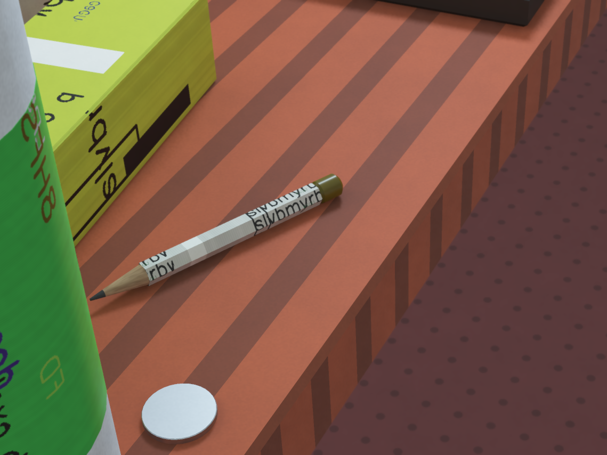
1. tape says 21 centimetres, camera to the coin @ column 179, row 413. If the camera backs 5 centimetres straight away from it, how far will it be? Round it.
26 centimetres
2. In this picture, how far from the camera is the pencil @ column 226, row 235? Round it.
25 centimetres
